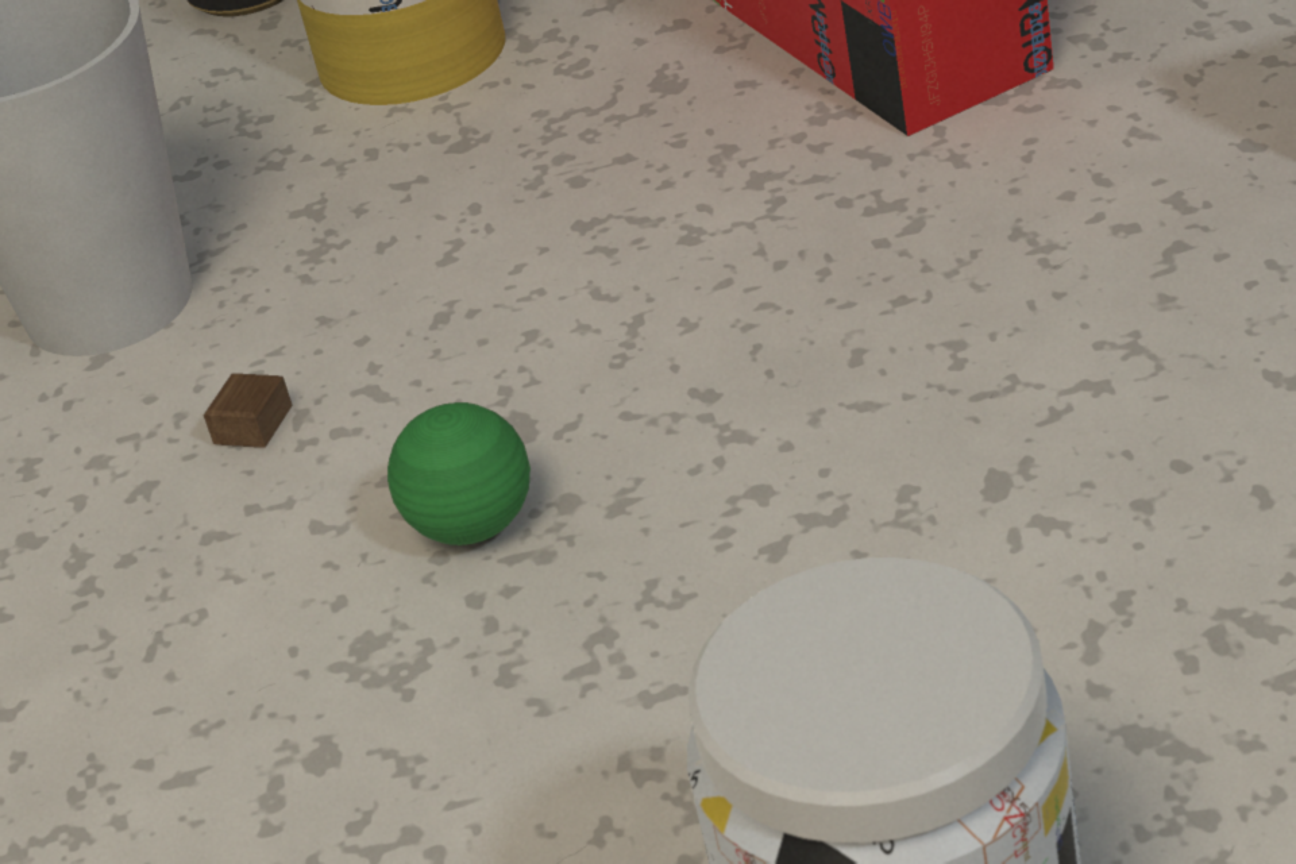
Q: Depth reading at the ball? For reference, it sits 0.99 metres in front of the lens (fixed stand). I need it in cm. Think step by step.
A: Distance ≈ 99.0 cm (from the question)
There's nothing to calculate: the depth is 99.0 cm.
